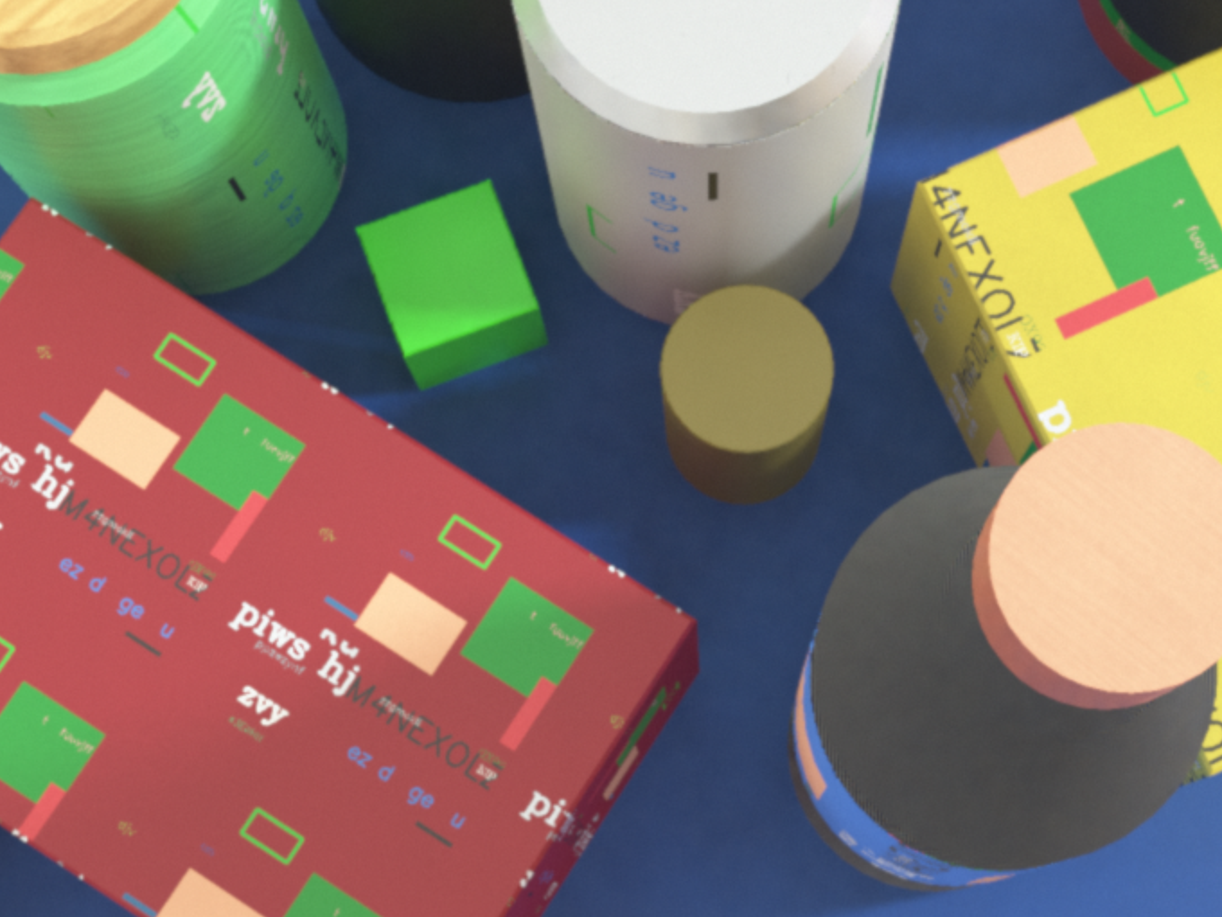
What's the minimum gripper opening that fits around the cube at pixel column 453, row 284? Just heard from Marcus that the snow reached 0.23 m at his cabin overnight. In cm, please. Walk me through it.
Distance ≈ 46.8 cm
Endpoints: (386, 310), (519, 261)
Span in pixels = √((519 − 386)² + (310 − 261)²) = 142 px
Focal length ≈ 2320 px
True span = distance × span in pixels ÷ focal length = 46.8 × 142 ÷ 2320 = 2.9 cm
